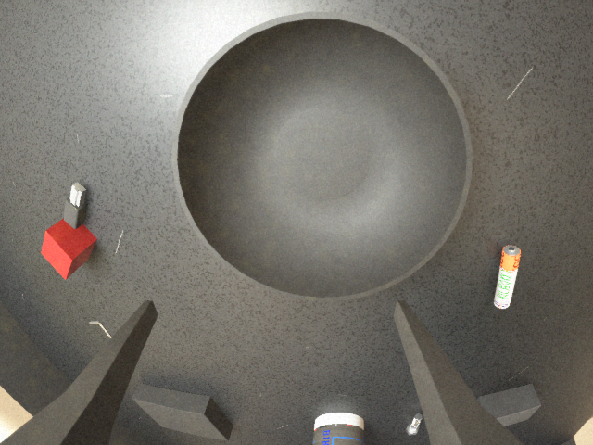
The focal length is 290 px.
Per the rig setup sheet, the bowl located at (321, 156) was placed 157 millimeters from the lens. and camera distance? The answer is 157 millimeters.
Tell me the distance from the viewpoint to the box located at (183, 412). The depth is 286 millimeters.
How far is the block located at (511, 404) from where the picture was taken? That's 230 millimeters.
